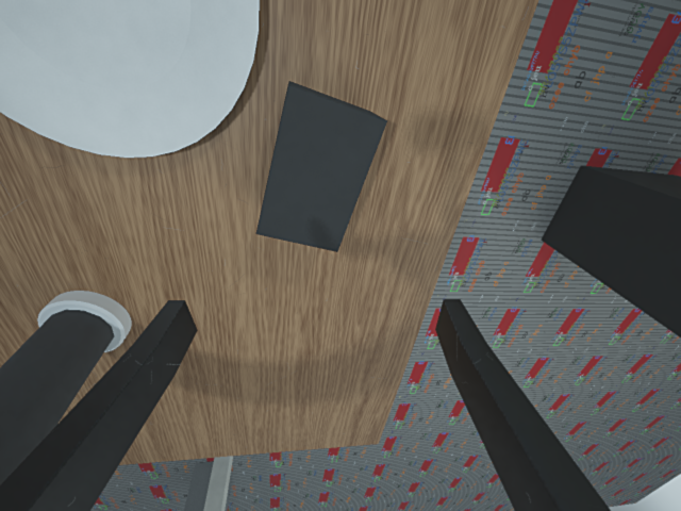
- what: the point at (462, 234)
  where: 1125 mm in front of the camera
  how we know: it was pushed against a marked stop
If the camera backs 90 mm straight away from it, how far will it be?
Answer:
1215 mm
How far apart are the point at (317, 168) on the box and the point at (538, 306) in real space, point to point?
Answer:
1543 mm
